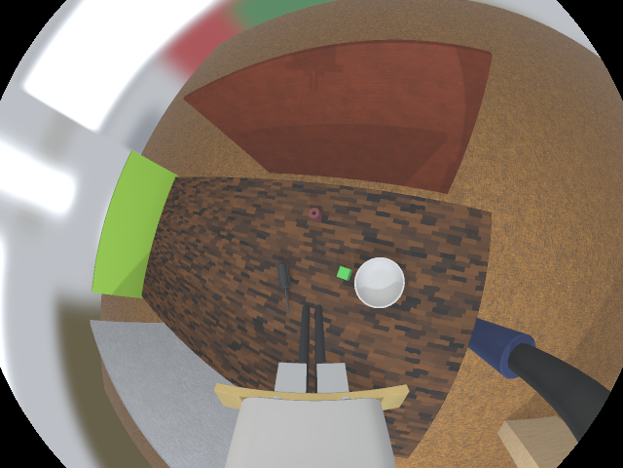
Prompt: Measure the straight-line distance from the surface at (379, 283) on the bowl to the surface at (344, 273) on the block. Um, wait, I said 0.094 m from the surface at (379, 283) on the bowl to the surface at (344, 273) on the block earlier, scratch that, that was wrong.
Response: 0.067 m.

